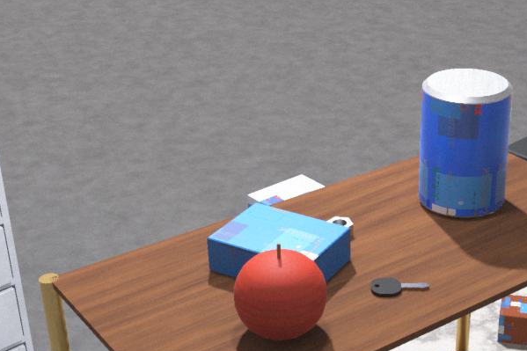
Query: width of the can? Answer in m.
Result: around 0.07 meters
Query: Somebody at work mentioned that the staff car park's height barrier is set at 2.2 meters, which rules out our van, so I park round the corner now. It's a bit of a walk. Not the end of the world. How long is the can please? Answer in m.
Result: around 0.12 meters
